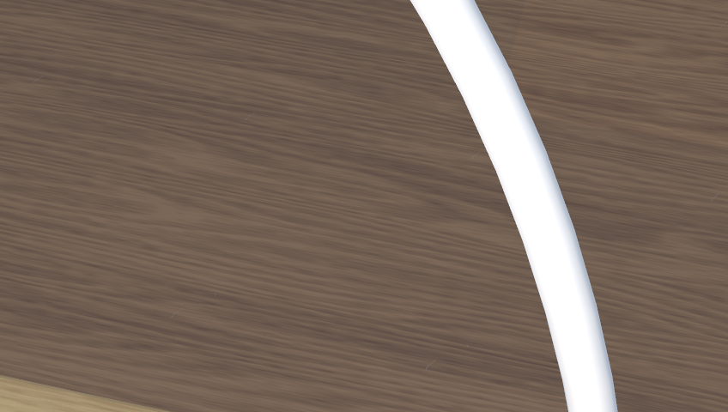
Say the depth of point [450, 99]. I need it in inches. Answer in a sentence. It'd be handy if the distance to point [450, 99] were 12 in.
The z-distance from the camera to point [450, 99] is 66 in.

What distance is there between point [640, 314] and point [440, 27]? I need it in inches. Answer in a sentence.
The vector from point [640, 314] to point [440, 27] has a length of 53 in.

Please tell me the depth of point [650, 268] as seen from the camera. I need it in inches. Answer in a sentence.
The range from the camera to point [650, 268] is 59 in.

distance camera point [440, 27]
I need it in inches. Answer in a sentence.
The camera is separated from point [440, 27] by 7 in.

